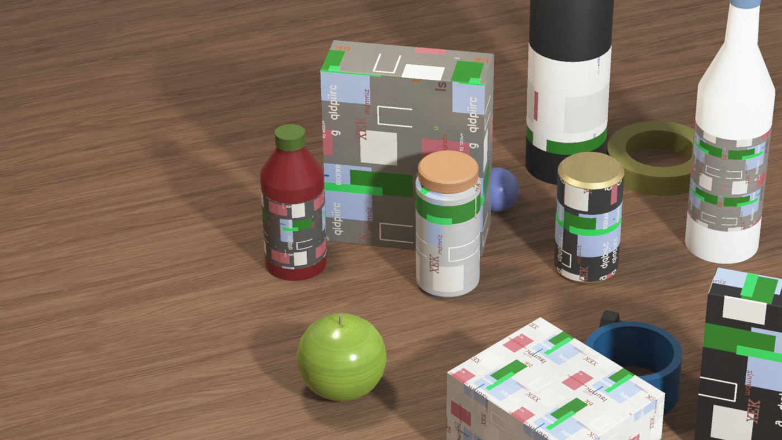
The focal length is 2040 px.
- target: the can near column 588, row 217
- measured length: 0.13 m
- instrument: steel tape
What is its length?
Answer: 0.13 m
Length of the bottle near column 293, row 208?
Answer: 0.16 m
